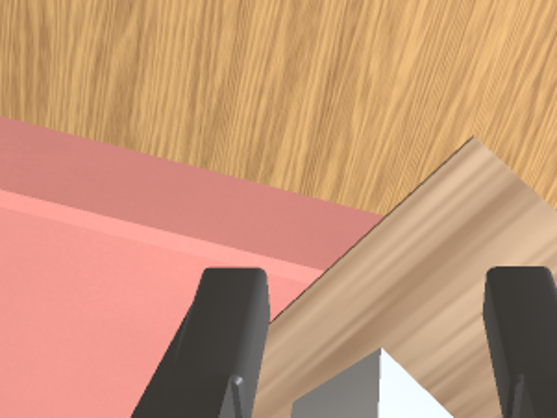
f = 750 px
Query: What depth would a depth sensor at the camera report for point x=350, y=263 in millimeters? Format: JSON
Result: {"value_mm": 127}
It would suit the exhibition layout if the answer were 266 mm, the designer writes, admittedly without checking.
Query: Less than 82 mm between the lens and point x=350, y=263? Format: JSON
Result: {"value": false}
